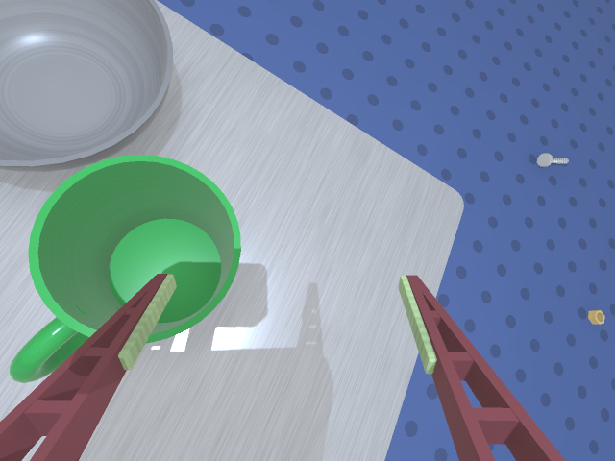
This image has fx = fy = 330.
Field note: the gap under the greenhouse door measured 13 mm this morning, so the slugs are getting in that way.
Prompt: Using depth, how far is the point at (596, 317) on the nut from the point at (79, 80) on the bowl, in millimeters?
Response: 499

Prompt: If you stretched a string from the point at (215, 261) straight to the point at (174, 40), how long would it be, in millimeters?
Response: 182

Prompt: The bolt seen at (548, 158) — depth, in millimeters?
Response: 353

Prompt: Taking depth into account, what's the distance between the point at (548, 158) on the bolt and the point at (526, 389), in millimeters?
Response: 233

